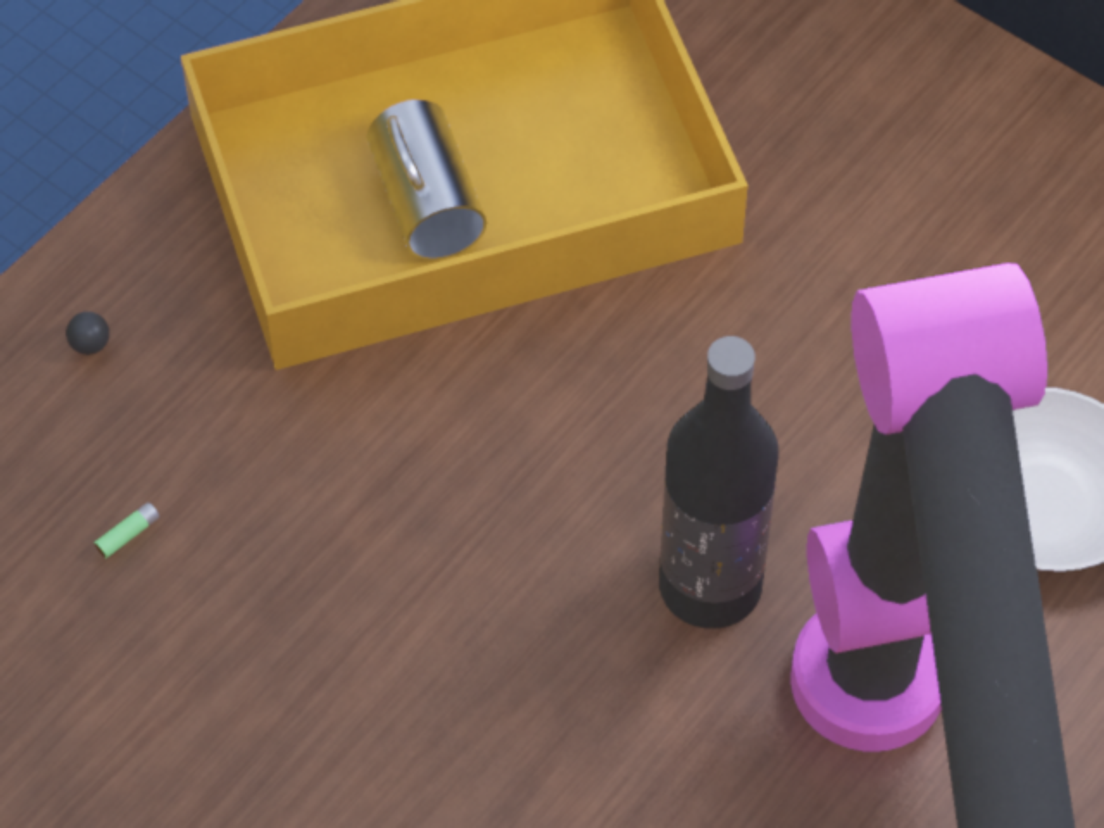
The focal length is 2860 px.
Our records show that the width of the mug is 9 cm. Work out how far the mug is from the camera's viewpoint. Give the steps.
True size = 9.0 cm (your figure)
Edge pixels: (387, 194), (464, 165)
Size in the image = √((464 - 387)² + (194 - 165)²) = 82 px
Depth = focal length · true size / size in the image = 2860 · 9.0 / 82 = 313.9 cm
